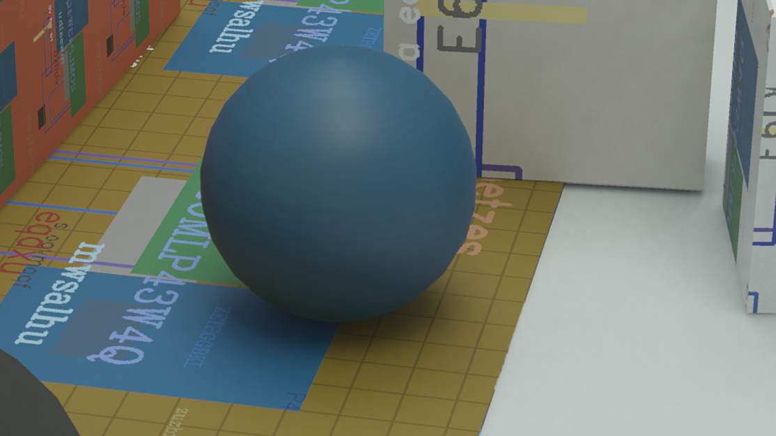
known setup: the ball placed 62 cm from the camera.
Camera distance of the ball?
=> 62 cm
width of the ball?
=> 6.6 cm
